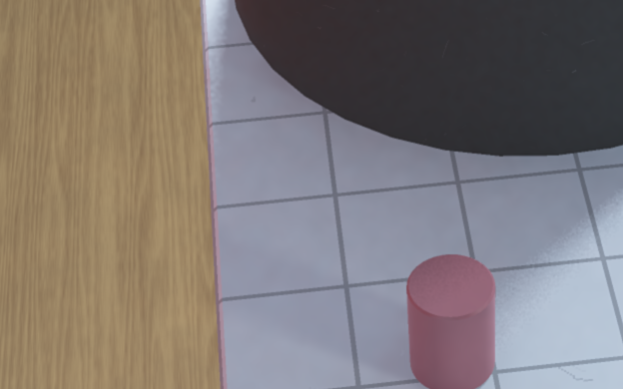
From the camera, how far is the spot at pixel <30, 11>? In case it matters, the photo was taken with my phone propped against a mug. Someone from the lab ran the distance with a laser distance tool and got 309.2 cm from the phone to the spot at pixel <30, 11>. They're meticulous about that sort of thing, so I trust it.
309.2 cm

